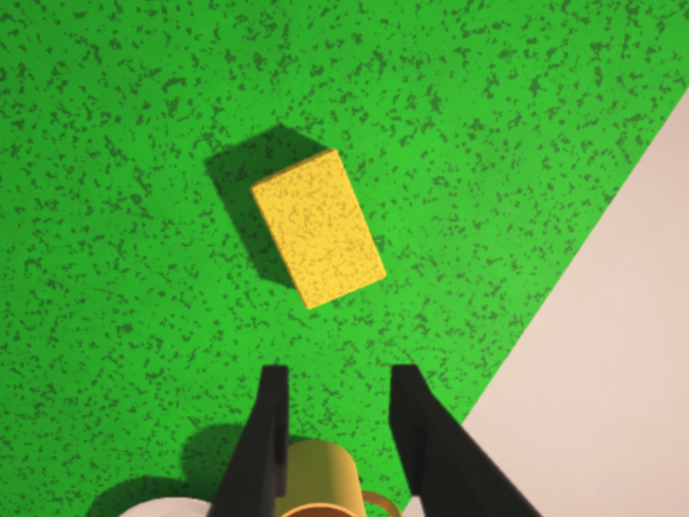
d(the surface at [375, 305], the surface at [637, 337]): 104 cm
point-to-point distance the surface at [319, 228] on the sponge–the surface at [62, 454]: 32 cm
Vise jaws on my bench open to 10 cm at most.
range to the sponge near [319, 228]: 32 cm
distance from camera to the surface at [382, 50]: 33 cm
